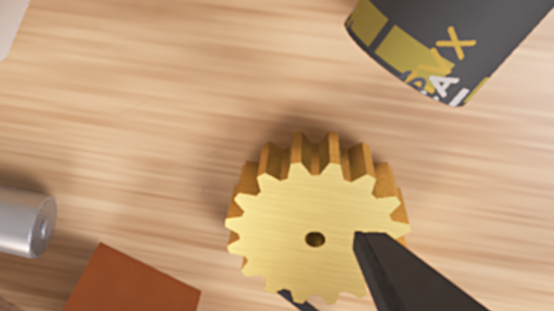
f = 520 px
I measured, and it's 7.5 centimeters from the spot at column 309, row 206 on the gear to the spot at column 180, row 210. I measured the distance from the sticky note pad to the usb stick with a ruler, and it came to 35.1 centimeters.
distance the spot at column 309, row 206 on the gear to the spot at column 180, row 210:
7.5 centimeters
